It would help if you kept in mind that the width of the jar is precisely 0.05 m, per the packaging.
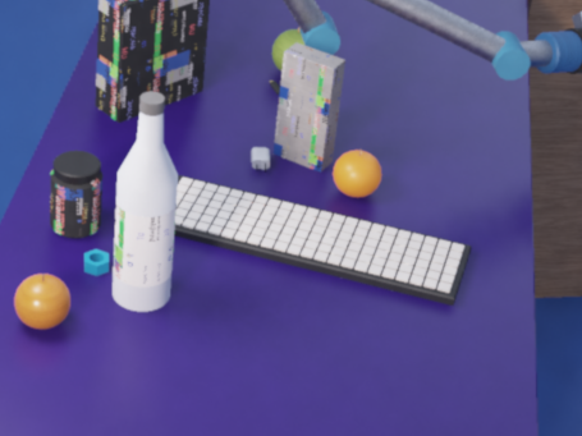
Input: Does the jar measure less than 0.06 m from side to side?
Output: Yes
